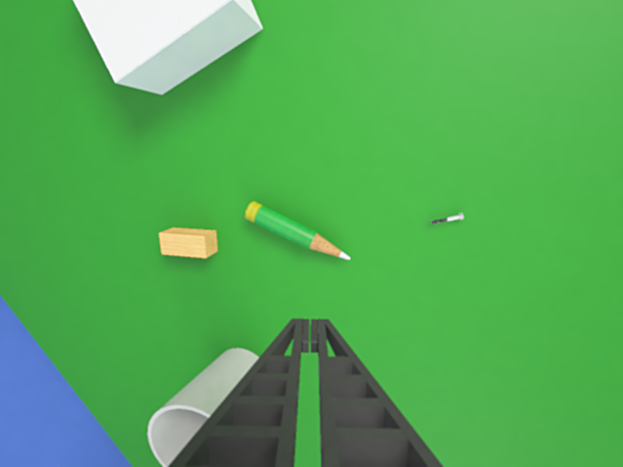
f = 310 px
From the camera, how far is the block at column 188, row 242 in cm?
~26.7 cm
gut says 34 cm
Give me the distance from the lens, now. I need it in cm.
~26.7 cm
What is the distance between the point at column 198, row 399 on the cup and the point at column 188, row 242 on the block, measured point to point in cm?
~12.4 cm
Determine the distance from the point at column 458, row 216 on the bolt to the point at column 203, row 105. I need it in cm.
~22 cm
